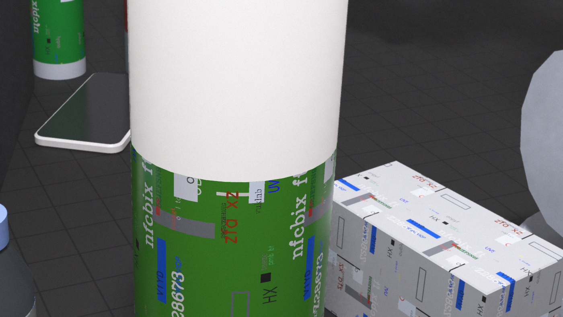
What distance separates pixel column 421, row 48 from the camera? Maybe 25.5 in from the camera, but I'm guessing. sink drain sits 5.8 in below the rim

39.4 in

